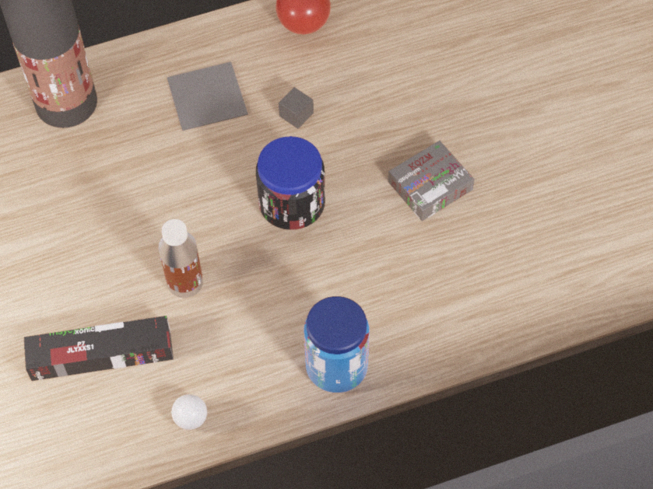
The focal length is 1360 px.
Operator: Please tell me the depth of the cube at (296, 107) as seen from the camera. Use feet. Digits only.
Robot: 6.1
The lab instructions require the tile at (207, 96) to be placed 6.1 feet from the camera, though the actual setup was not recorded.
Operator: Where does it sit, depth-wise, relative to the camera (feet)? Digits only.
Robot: 6.3
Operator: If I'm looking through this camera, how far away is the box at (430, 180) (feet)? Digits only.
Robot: 5.9
